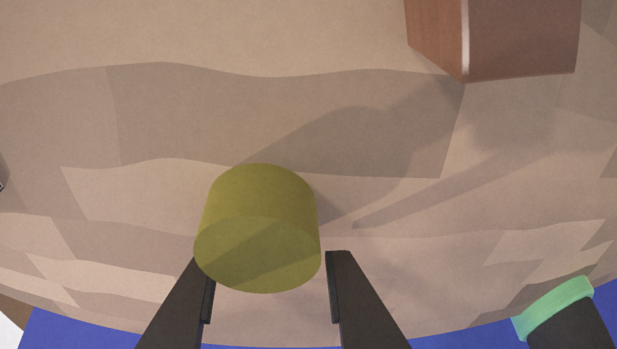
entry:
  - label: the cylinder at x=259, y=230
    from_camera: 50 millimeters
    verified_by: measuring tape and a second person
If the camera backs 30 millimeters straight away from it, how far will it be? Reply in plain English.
That comes to 80 millimeters.
